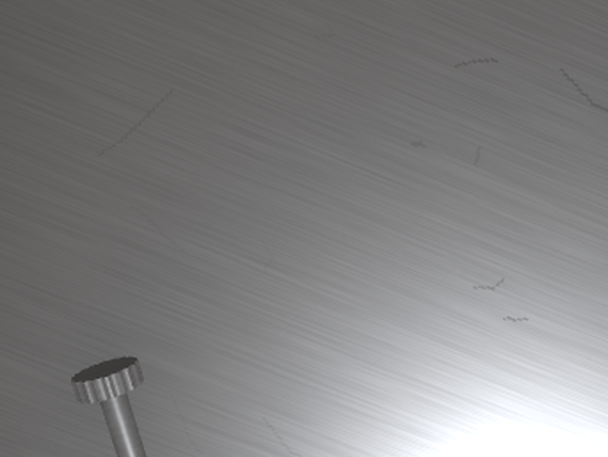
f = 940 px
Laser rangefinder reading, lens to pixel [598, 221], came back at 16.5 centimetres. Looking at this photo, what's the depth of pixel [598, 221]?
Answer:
16.5 centimetres
